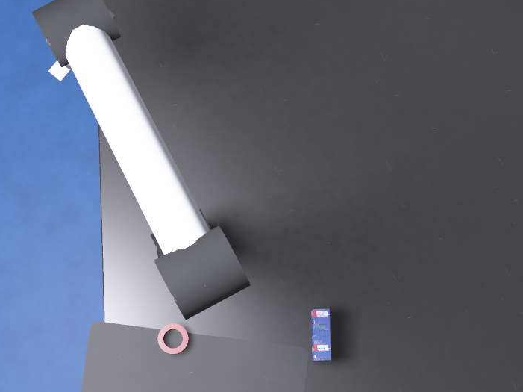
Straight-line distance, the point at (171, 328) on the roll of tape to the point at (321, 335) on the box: 0.25 metres.
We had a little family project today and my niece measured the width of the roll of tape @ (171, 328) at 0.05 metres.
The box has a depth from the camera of 2.17 metres.
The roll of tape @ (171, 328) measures 0.05 metres across.
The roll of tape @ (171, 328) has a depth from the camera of 2.22 metres.
